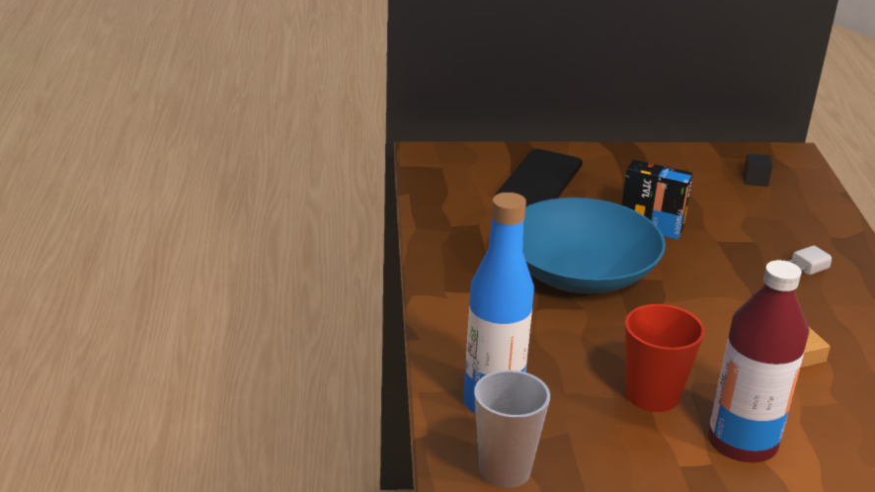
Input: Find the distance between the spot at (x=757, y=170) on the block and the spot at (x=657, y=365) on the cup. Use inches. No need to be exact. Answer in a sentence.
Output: From the spot at (x=757, y=170) on the block to the spot at (x=657, y=365) on the cup it is 21 inches.
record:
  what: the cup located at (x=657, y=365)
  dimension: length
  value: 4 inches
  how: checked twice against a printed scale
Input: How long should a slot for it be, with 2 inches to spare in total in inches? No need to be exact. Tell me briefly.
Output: That comes to 6 inches.
